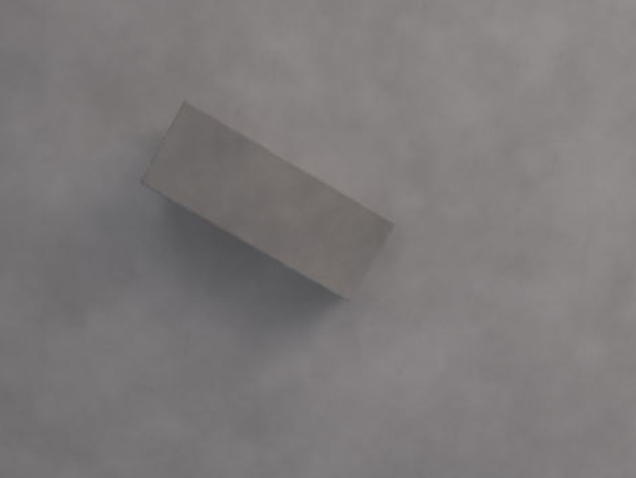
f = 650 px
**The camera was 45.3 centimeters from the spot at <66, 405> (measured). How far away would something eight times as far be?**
362.4 centimeters

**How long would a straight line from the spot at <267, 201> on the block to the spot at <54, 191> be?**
roughly 15.2 centimeters

